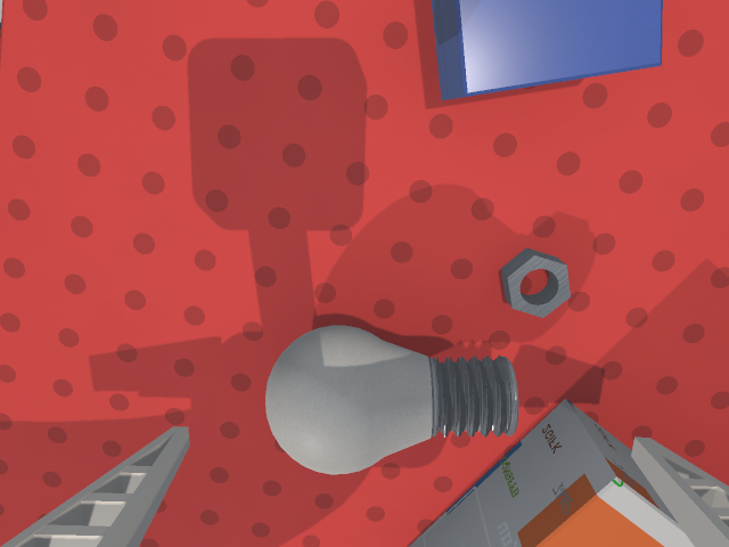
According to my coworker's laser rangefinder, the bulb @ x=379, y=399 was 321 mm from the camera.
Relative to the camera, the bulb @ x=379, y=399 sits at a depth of 321 mm.
